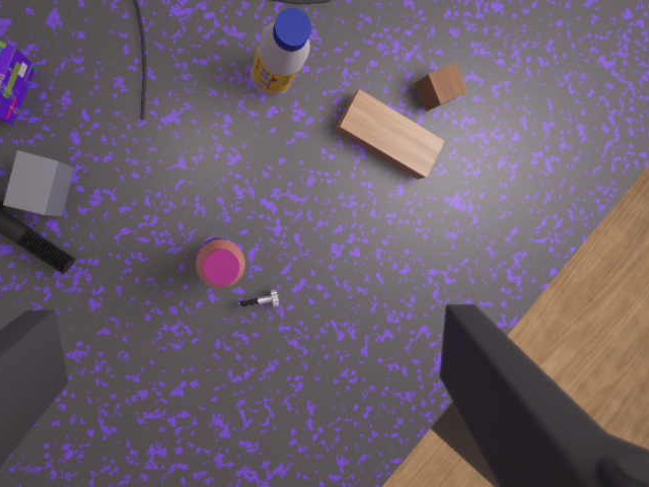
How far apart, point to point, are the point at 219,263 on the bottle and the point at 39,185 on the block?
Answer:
17.8 cm
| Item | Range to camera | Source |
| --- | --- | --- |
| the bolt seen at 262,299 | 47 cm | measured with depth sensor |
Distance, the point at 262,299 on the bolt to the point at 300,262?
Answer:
5.8 cm
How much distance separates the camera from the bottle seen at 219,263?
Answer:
37 cm
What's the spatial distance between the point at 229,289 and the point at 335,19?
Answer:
30.4 cm
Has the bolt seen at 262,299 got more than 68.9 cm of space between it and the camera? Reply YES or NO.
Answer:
NO
